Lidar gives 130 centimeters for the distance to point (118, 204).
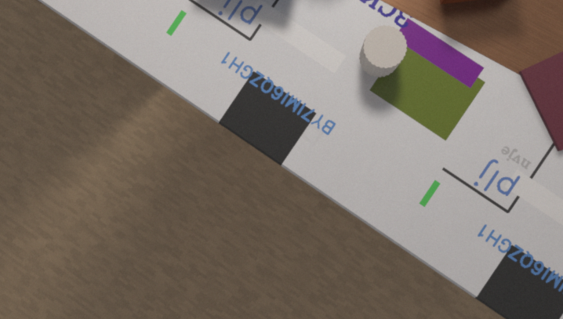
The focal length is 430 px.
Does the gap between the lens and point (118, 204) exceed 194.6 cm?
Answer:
No.
